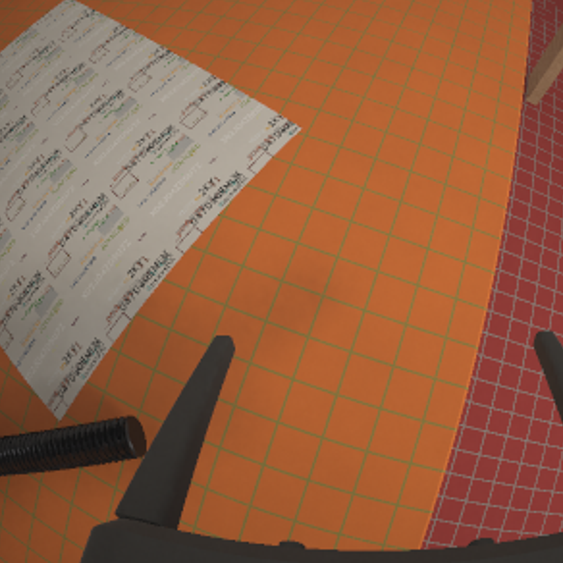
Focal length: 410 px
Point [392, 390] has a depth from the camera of 18.2 centimetres.
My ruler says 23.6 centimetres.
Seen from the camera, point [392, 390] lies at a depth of 23.6 centimetres.
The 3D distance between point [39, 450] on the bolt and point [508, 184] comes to 37.4 centimetres.
